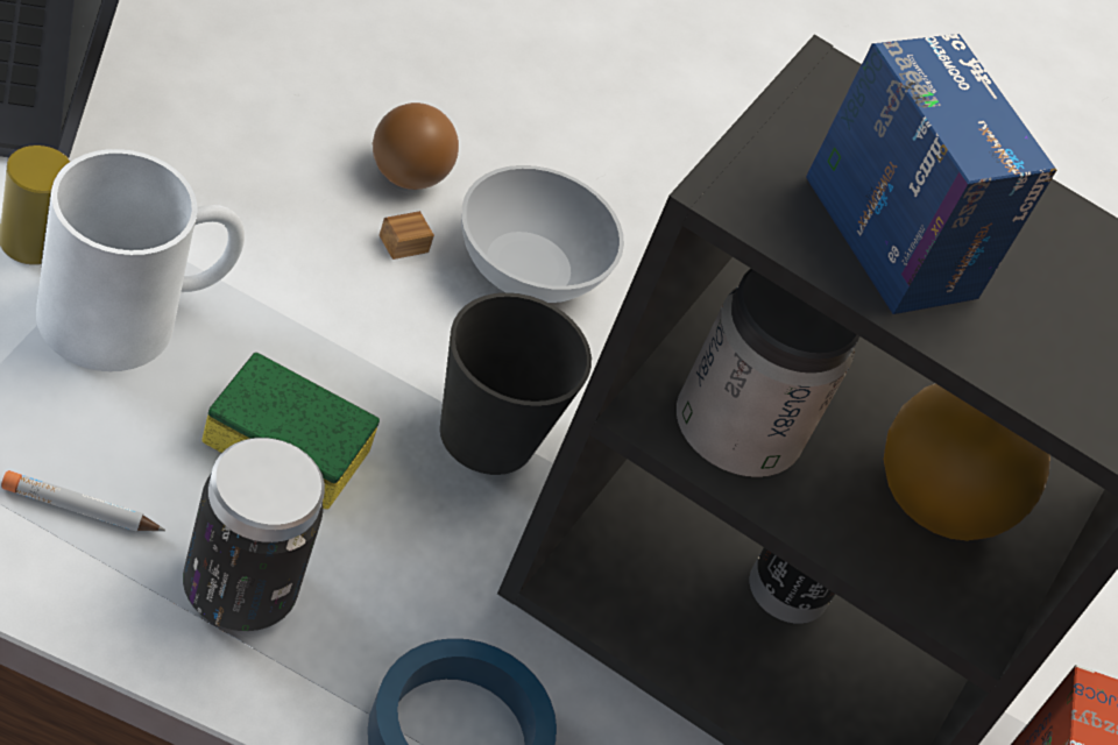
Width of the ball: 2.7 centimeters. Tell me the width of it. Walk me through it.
Physical size: about 2.7 cm (as stated)
So the width is 2.7 cm.
